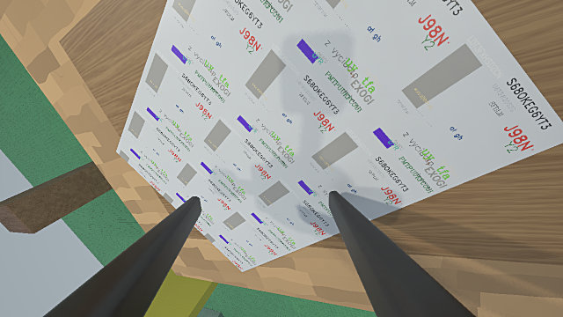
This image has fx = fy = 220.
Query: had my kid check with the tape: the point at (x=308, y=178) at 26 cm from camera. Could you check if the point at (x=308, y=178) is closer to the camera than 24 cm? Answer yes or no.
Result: No
